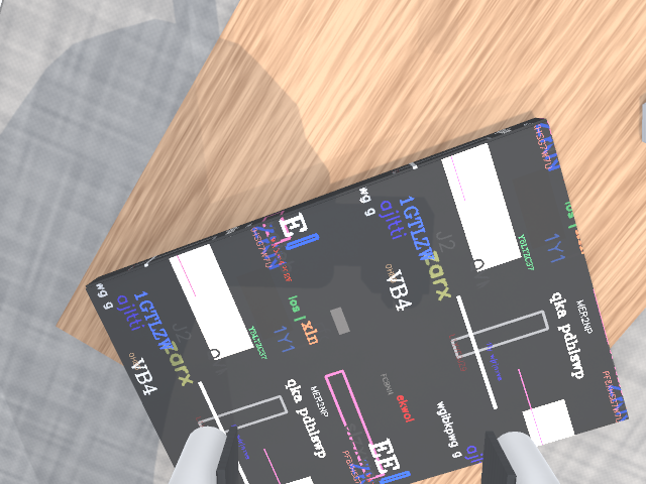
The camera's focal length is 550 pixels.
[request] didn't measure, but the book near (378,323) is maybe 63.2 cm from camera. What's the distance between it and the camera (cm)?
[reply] 23.5
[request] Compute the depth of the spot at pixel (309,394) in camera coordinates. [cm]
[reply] 24.5
